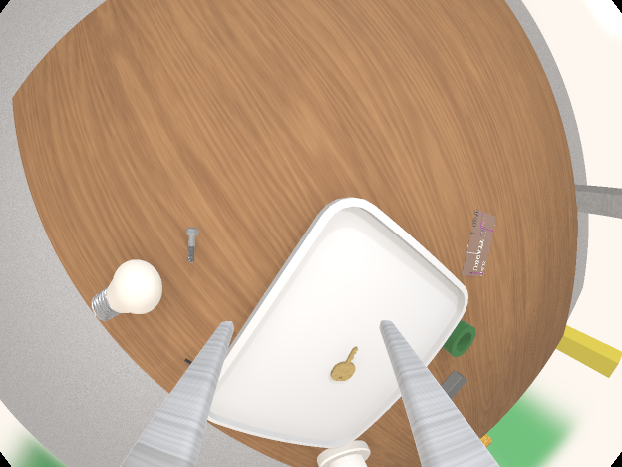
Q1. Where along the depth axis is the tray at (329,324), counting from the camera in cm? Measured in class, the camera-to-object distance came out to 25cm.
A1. 25cm

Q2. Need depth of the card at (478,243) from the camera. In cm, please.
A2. ~29.2cm

